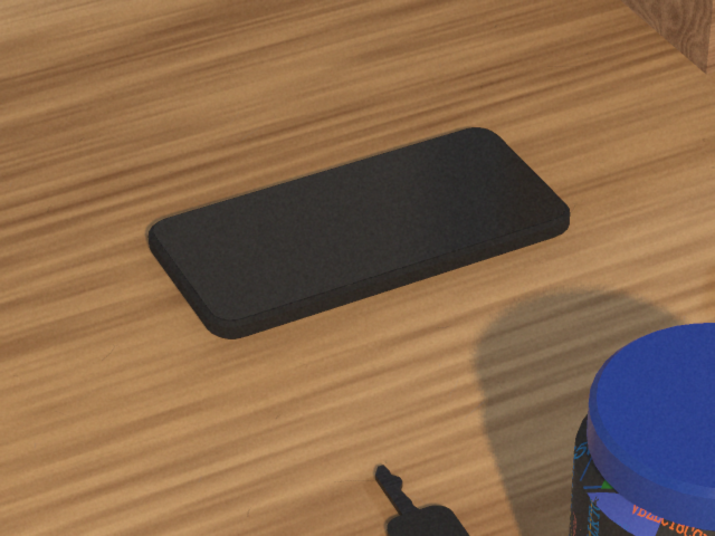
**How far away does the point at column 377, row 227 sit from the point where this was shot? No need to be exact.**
about 83cm

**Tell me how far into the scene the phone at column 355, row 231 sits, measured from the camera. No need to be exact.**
about 83cm

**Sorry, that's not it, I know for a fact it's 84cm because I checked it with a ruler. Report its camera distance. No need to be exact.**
84cm

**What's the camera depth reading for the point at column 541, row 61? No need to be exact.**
about 94cm

